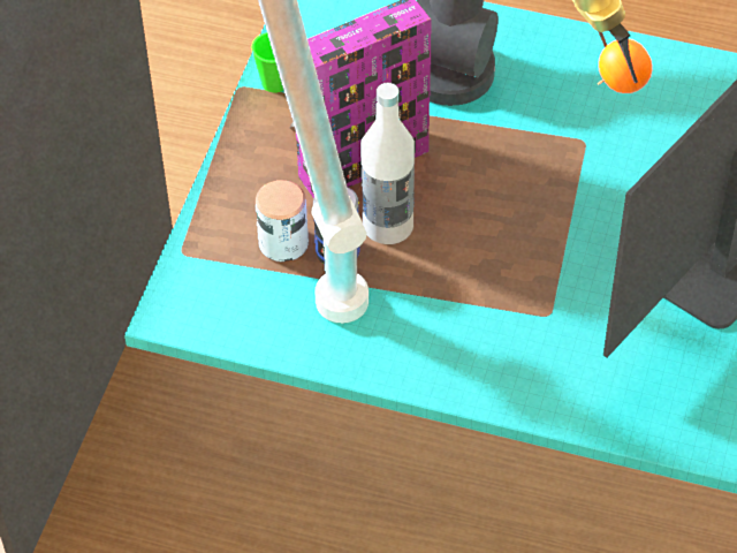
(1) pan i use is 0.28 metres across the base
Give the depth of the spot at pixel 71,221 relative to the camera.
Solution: Around 3.52 metres.
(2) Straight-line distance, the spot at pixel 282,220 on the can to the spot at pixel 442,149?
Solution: It comes to 0.34 metres.
